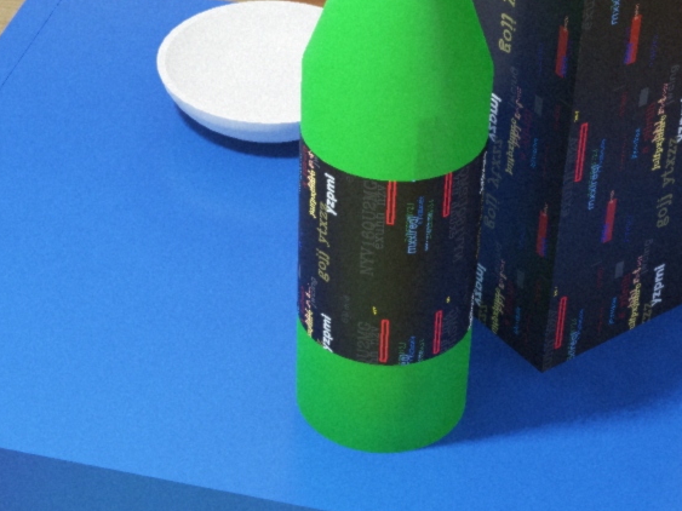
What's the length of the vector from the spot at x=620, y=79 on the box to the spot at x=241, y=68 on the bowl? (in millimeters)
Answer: 248 mm.
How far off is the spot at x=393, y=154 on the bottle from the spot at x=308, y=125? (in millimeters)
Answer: 32 mm.
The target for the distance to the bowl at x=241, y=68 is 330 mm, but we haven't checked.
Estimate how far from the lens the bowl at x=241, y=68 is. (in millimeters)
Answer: 875 mm.
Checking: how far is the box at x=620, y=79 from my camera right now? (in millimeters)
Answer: 667 mm.
